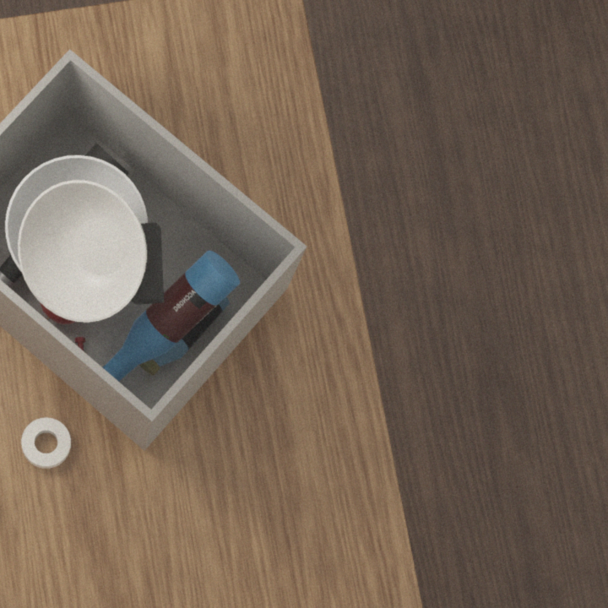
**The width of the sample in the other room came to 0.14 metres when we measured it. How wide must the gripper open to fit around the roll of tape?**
approx. 0.06 metres

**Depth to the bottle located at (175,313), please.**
approx. 2.59 metres

